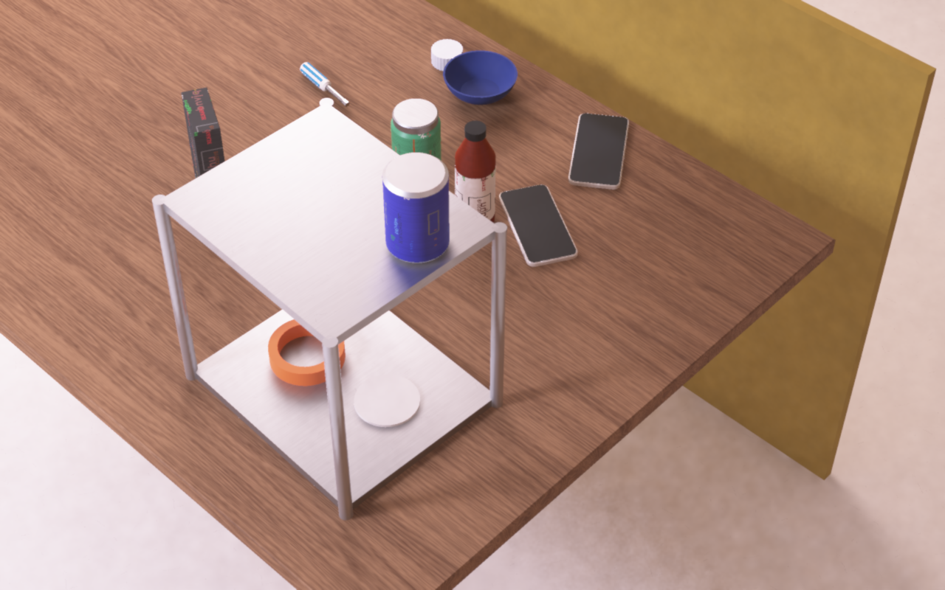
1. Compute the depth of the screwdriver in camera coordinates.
About 2.59 m.
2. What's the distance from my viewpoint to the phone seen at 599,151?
About 2.49 m.
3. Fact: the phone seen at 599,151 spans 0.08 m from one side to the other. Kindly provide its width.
0.08 m.
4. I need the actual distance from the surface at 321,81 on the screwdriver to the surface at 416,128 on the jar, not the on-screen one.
About 0.3 m.
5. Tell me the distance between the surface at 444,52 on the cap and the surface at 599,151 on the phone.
About 0.34 m.
